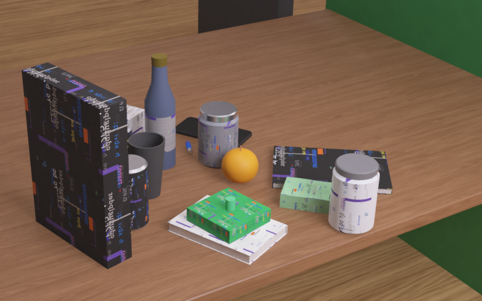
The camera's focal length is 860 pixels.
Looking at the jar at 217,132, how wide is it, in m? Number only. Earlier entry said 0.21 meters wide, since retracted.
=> 0.08
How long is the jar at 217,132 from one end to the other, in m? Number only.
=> 0.13
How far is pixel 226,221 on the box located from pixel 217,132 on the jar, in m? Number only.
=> 0.26
